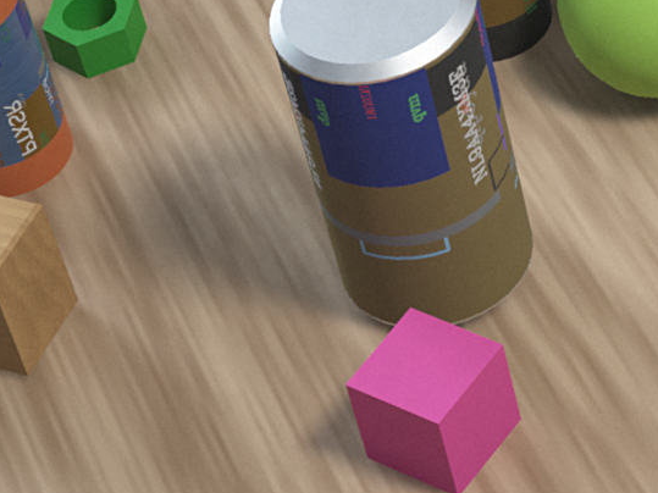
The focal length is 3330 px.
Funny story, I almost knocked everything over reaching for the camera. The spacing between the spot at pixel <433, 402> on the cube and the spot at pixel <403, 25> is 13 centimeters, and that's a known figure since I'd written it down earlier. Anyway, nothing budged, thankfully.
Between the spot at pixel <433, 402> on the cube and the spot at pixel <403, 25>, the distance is 13 centimeters.
